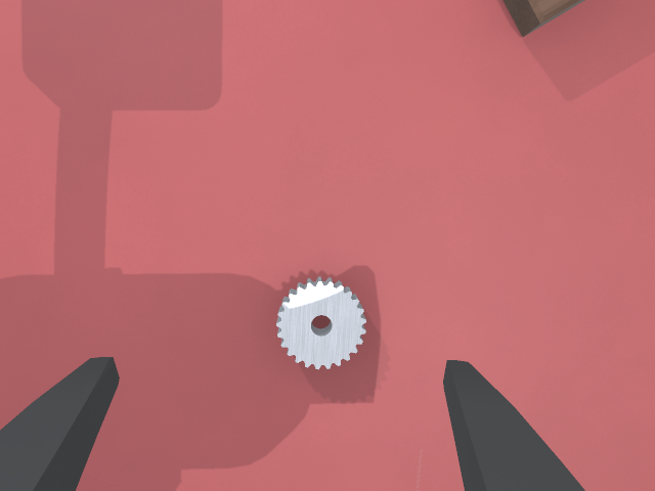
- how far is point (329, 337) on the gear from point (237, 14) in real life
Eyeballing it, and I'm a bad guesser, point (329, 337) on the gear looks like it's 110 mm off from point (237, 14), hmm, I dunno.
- 105 mm
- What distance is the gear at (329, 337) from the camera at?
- 162 mm
